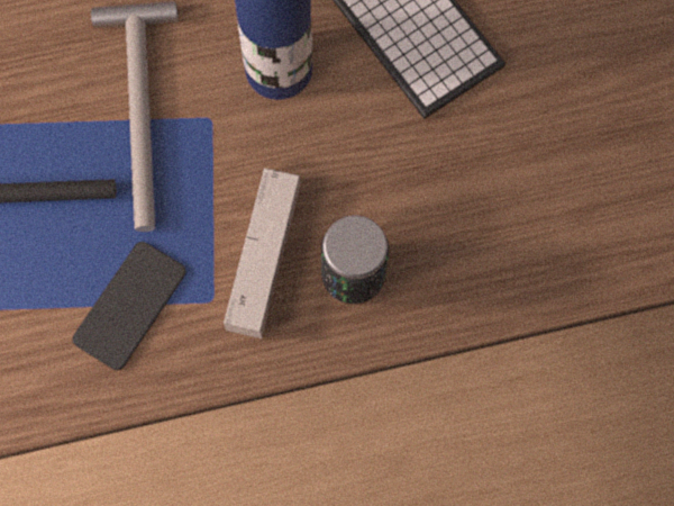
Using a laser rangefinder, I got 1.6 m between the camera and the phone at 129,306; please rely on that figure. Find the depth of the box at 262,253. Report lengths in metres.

roughly 1.59 m

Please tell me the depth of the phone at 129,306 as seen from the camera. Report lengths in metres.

1.6 m

